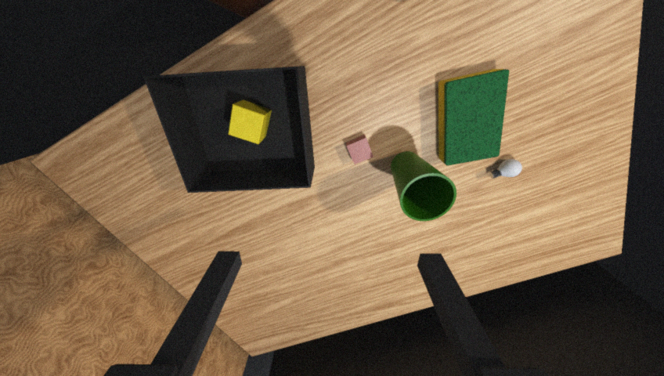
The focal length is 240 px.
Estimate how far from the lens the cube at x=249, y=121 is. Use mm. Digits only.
306

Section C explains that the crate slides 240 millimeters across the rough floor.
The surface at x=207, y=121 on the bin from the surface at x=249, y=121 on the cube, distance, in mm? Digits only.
86

